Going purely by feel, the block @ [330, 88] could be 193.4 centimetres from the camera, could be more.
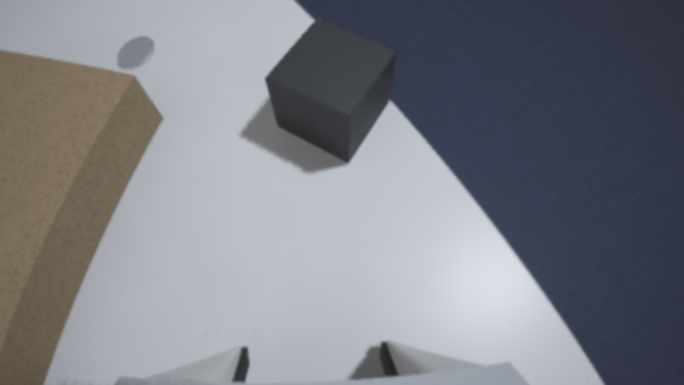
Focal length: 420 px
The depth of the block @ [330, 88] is 15.7 centimetres.
